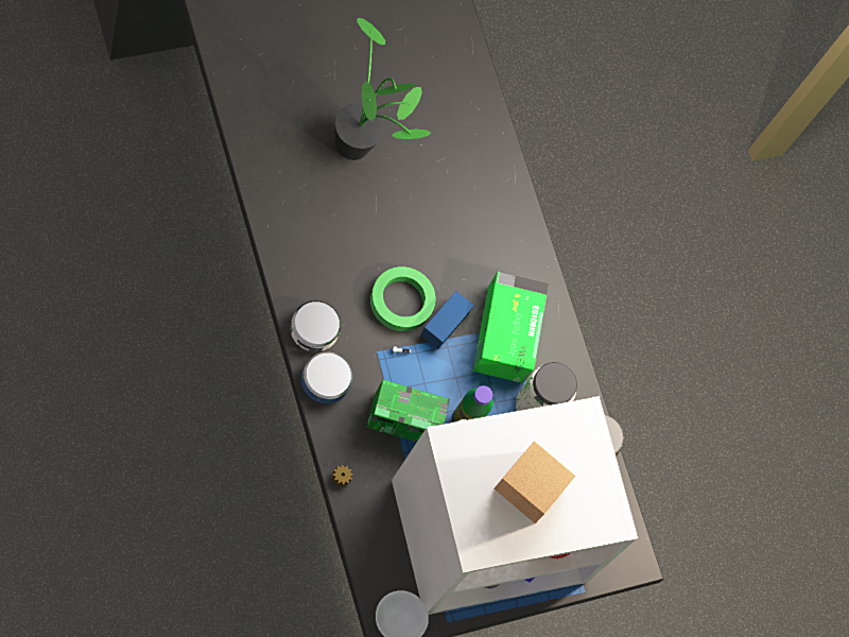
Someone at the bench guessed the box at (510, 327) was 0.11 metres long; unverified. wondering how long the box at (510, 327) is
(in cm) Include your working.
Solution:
Distance from the camera ≈ 386.6 cm
Opposite edges: (502, 377), (519, 277)
Apparent span = √((519 − 502)² + (377 − 277)²) = 101 px
Focal length ≈ 2220 px
True span = distance from the camera × apparent span / focal length = 386.6 × 101 / 2220 = 17.6 cm
